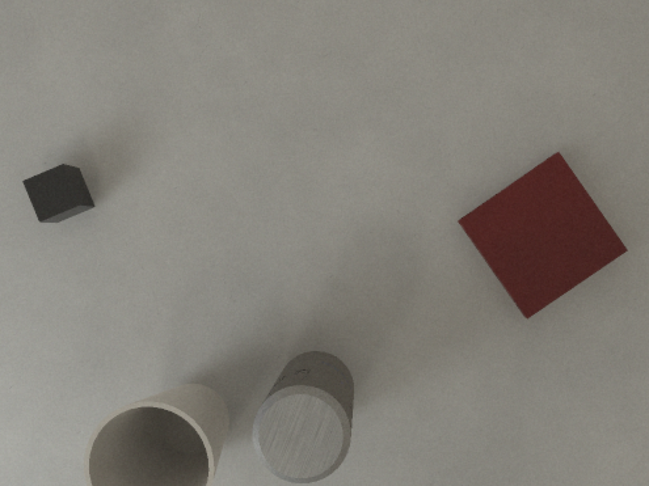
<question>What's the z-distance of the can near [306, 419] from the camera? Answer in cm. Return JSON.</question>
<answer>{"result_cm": 41.2}</answer>
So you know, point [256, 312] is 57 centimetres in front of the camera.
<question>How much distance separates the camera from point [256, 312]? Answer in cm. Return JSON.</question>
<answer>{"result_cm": 57}</answer>
